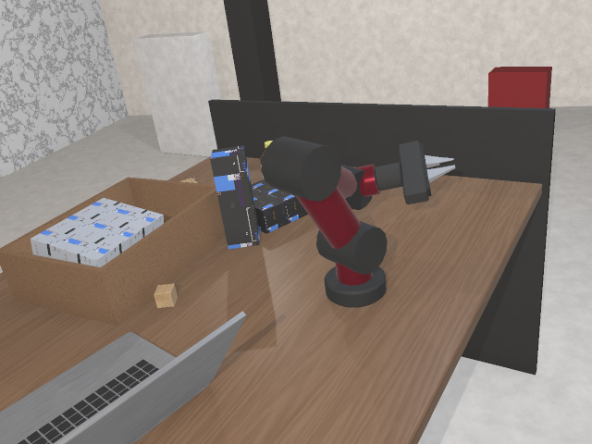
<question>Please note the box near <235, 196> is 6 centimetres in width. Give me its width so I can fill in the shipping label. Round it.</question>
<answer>6 centimetres wide.</answer>
